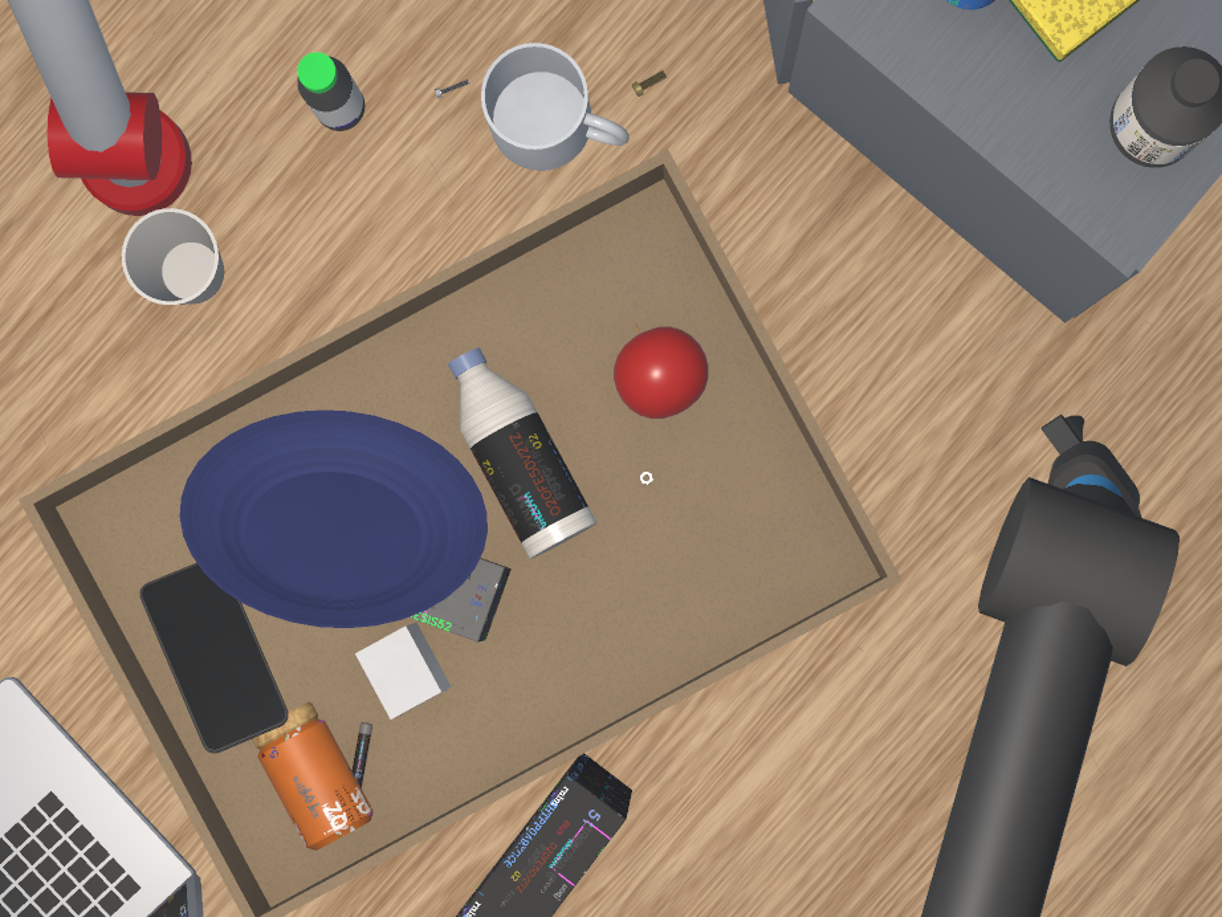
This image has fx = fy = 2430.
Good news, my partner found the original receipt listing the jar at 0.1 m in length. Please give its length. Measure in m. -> 0.1
